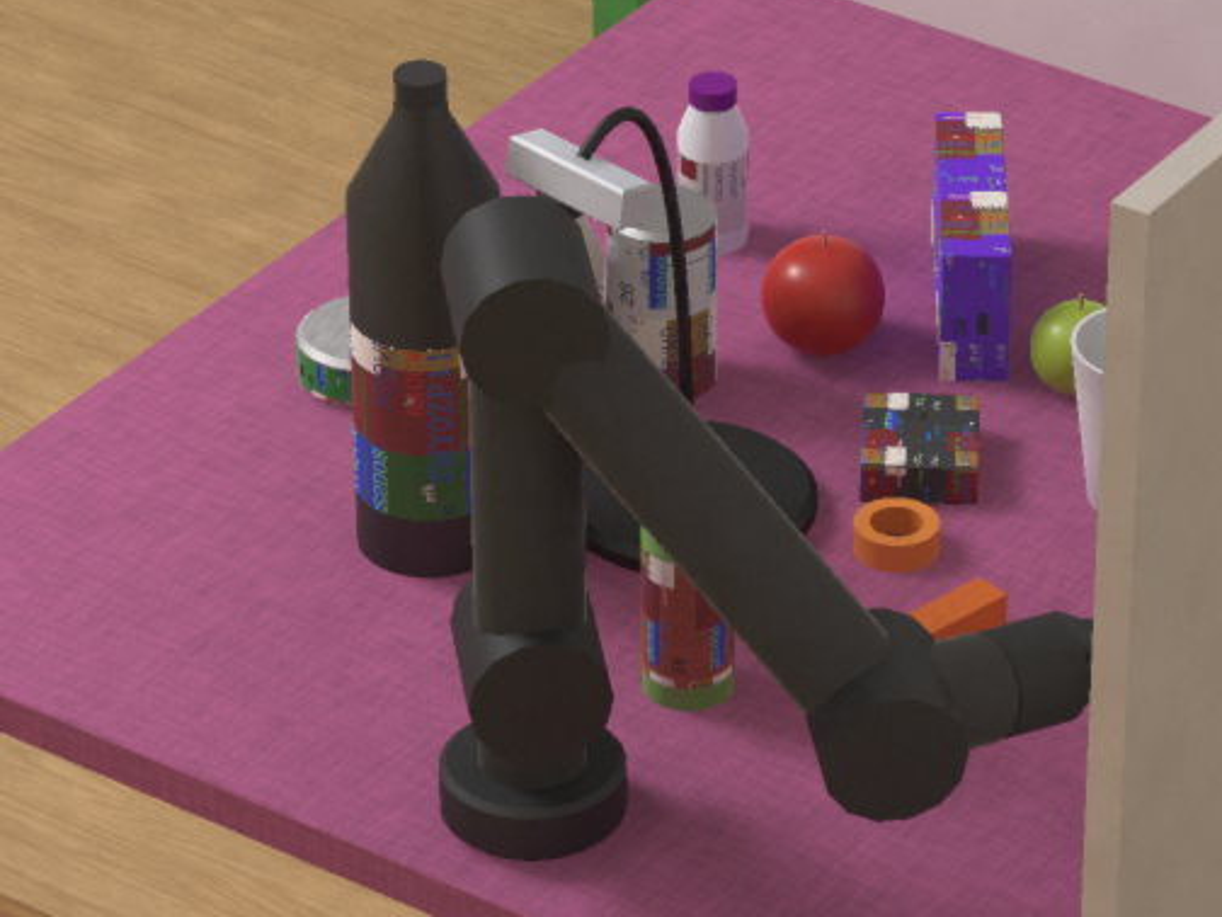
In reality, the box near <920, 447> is 0.07 meters wide.
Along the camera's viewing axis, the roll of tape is 3.58 meters out.
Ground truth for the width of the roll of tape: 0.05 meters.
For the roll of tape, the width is 0.05 meters.
